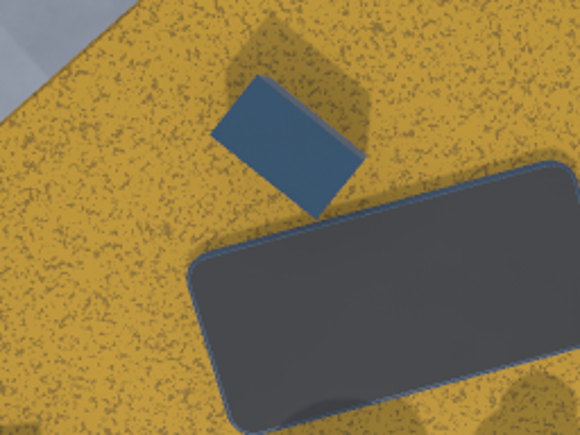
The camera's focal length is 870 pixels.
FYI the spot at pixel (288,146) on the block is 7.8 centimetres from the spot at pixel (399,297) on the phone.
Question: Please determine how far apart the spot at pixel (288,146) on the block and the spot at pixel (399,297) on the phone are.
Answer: 7.8 centimetres

